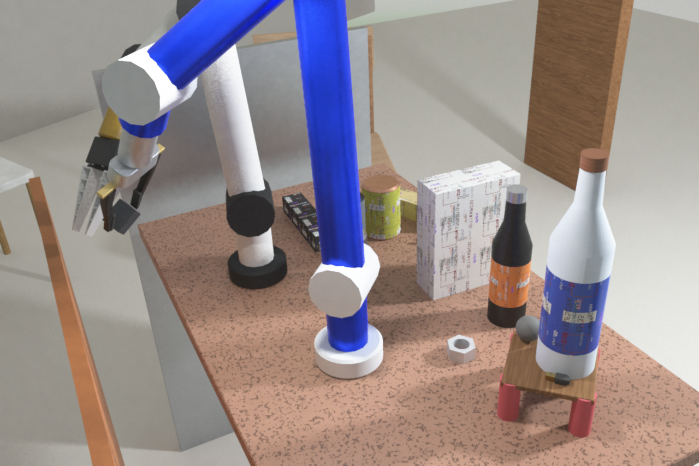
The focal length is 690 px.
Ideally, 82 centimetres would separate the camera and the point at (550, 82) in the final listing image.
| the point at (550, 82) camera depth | 307.2 centimetres |
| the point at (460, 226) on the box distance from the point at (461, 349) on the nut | 20.5 centimetres |
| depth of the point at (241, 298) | 119.6 centimetres |
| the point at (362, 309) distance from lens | 98 centimetres |
